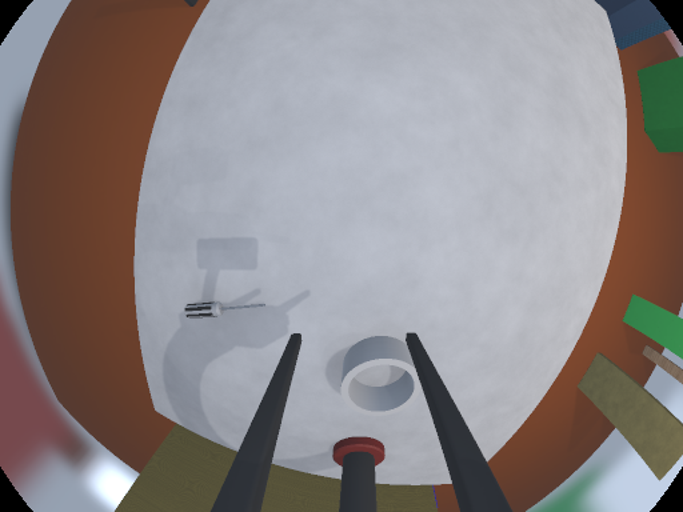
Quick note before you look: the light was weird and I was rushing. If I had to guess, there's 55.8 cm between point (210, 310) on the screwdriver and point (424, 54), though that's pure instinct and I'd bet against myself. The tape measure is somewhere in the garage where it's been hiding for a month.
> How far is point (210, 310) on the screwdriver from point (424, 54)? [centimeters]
40.7 cm
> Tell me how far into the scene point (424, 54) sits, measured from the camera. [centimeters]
21.4 cm
